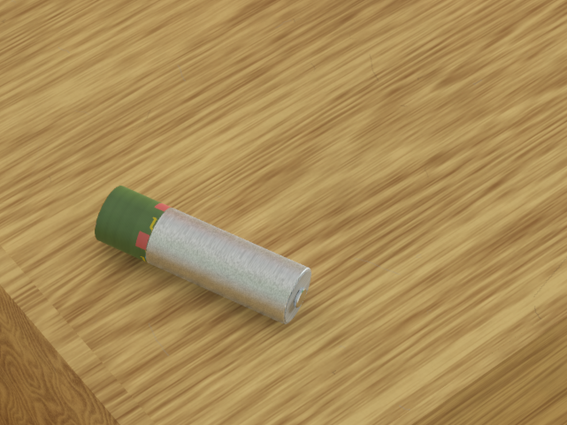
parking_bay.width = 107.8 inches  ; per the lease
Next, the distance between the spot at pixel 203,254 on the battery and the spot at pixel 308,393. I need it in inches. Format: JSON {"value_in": 2}
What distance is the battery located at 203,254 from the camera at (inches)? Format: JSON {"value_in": 24.2}
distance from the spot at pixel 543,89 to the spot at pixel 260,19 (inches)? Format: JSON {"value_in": 3.8}
